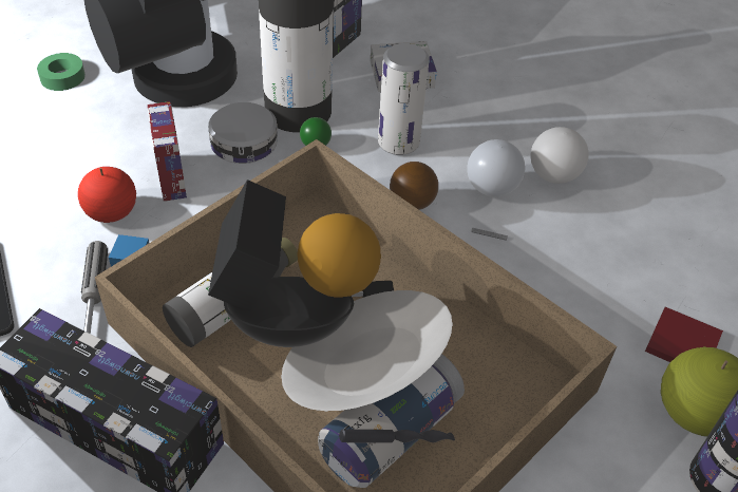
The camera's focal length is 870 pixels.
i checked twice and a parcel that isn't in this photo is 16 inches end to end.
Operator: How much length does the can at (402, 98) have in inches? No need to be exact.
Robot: 5
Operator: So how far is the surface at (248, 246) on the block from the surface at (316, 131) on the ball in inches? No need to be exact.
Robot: 12
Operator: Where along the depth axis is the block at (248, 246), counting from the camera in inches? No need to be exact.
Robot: 31
